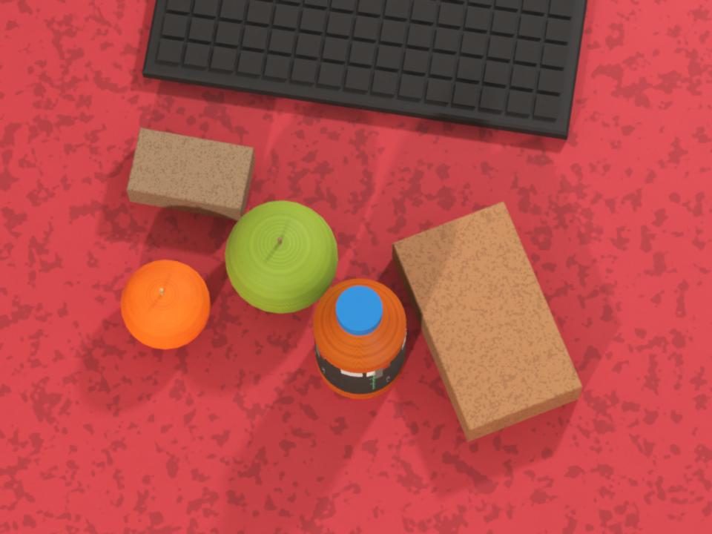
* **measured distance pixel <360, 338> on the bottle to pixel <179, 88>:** 0.9 ft
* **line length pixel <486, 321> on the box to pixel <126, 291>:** 0.8 ft
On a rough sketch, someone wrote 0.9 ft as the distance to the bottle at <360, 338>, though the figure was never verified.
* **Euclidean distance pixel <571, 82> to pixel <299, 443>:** 1 ft
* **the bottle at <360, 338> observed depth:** 6.1 ft
